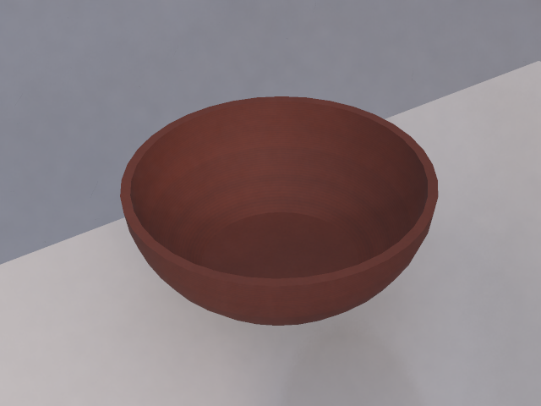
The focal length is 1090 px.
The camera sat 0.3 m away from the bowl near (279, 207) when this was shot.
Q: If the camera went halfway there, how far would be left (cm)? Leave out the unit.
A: 15
